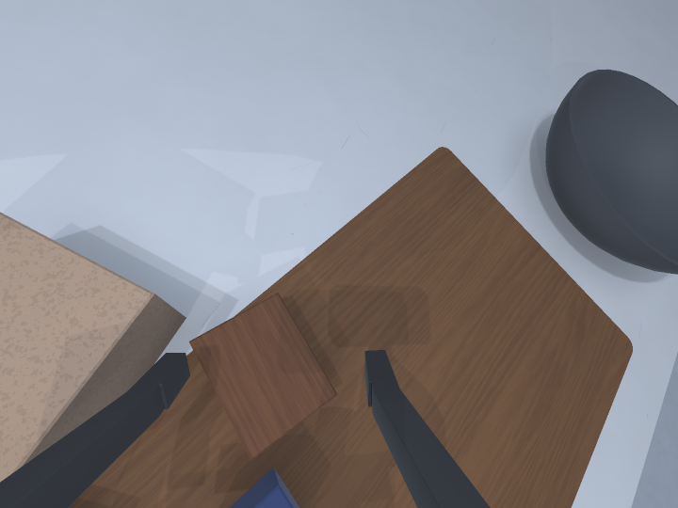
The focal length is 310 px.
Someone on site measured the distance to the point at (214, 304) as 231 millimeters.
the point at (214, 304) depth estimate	231 millimeters
